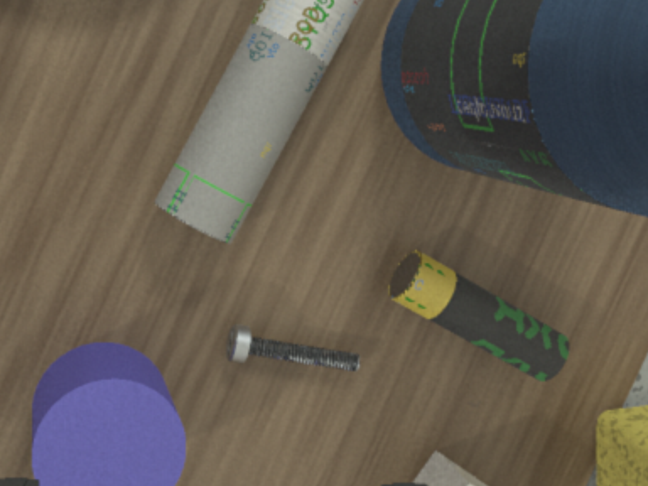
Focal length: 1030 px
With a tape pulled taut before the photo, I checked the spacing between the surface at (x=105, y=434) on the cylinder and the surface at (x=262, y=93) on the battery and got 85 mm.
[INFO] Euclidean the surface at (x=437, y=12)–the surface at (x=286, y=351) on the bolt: 93 mm.
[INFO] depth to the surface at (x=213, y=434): 270 mm.
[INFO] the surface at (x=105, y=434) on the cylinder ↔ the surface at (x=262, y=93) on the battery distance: 85 mm.
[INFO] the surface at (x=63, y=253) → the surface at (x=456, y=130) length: 100 mm.
